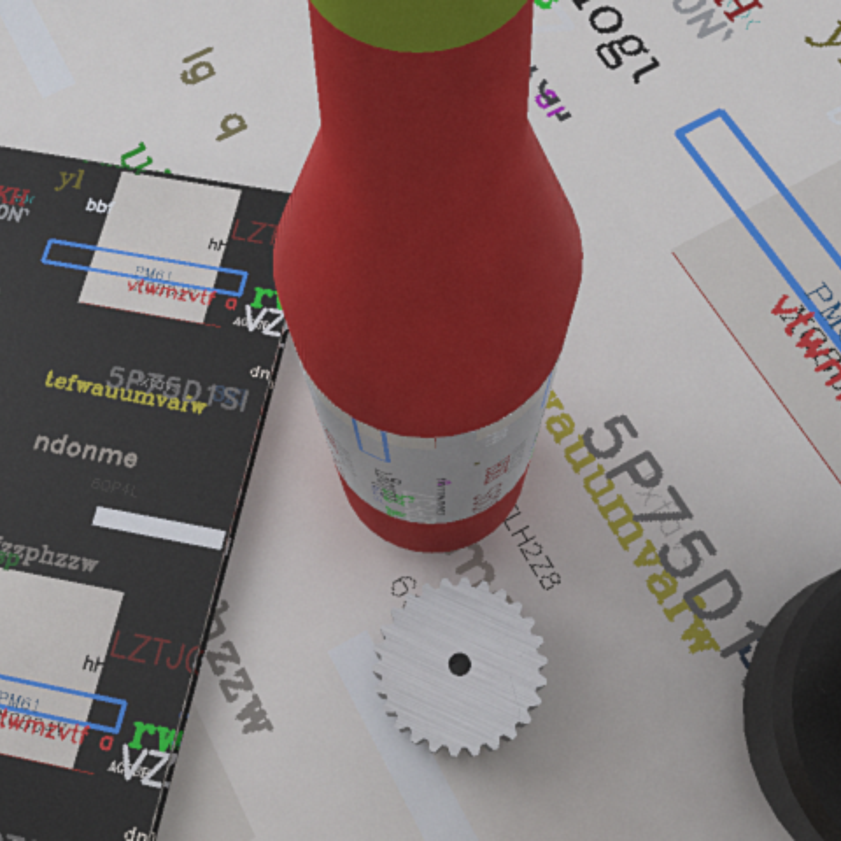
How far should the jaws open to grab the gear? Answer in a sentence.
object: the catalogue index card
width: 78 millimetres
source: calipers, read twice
The true width of the gear is 47 millimetres.
